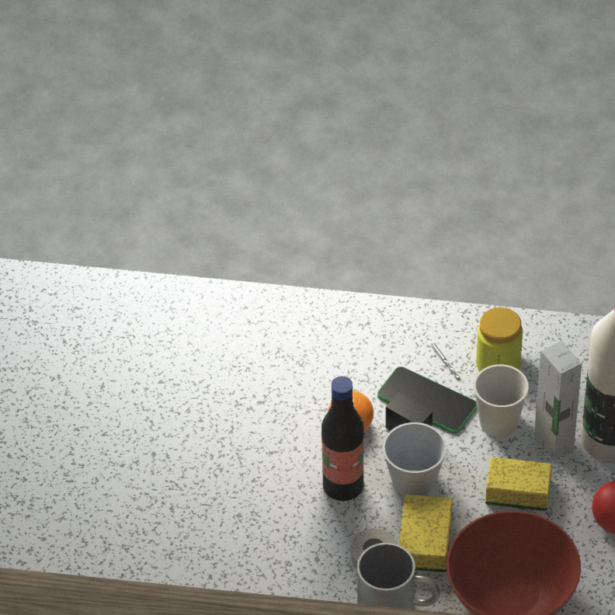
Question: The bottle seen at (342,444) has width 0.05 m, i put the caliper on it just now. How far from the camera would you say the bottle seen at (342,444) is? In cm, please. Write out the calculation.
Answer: True span ≈ 5.0 cm (given)
Edges: (321, 438), (363, 438)
Span in the image = 363 − 321 = 42 px
Focal length ≈ 2590 px
Distance from the camera = focal length × true span / span in the image = 2590 × 5.0 / 42 = 308.3 cm
